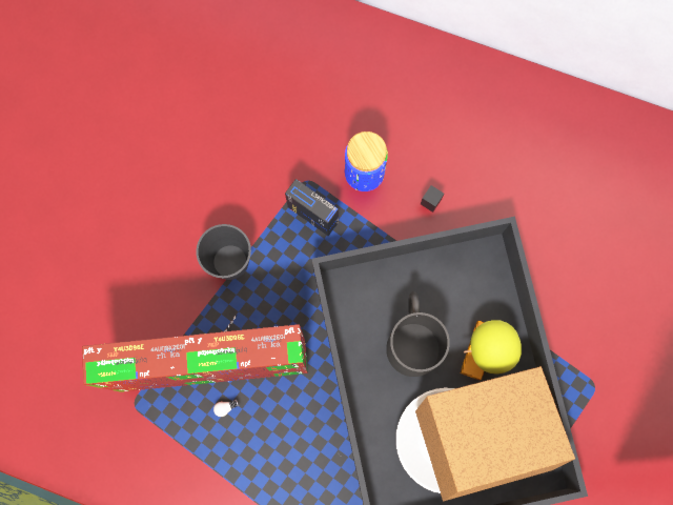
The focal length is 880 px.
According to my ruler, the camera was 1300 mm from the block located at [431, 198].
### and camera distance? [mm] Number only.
1300

